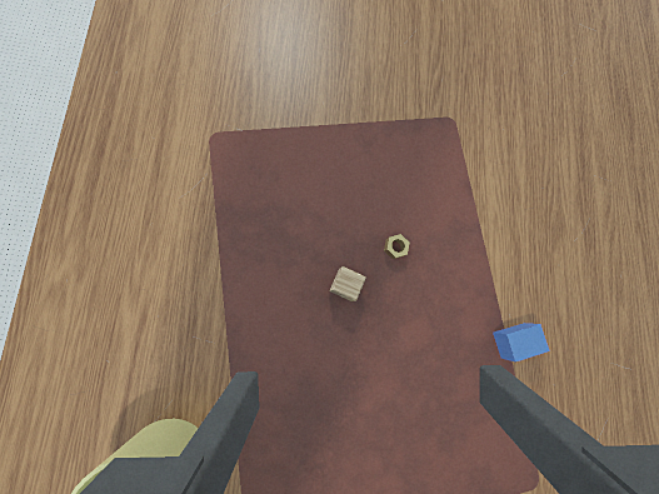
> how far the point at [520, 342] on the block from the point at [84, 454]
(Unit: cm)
47.5
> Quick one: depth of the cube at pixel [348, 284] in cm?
33.5
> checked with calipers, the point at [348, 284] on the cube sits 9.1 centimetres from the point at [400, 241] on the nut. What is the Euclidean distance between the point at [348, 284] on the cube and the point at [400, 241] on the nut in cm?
9.1
